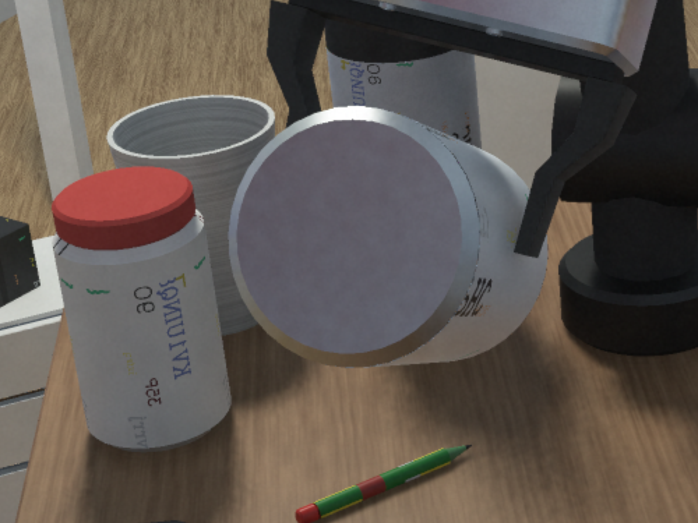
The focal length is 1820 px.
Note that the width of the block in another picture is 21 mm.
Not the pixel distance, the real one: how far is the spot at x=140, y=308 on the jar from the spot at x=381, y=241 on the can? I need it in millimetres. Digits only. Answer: 356
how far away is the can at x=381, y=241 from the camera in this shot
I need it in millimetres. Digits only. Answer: 508
